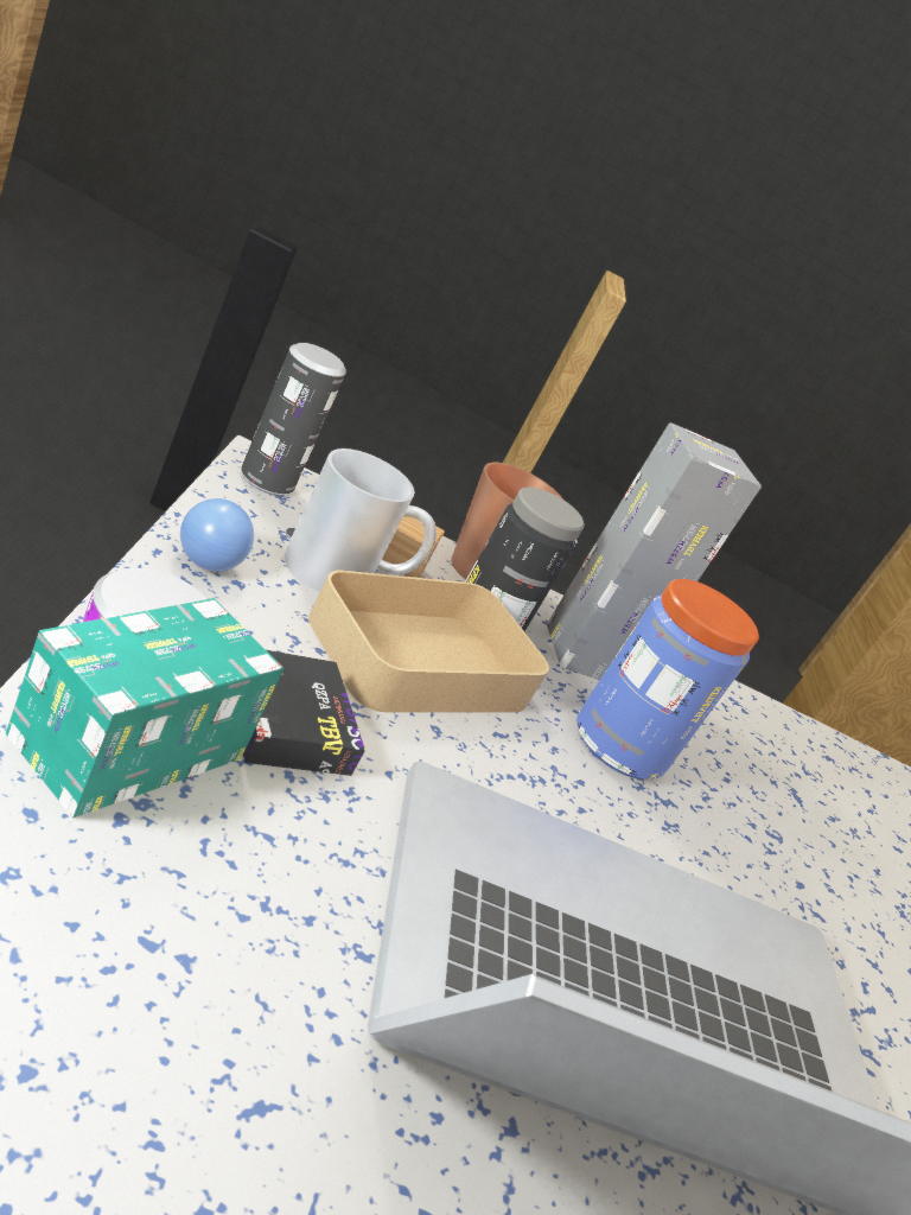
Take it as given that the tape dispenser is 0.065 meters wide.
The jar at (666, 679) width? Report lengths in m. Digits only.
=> 0.084
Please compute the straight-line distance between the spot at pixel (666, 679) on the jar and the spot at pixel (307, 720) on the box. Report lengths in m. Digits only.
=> 0.287
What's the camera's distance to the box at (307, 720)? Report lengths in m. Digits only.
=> 0.713
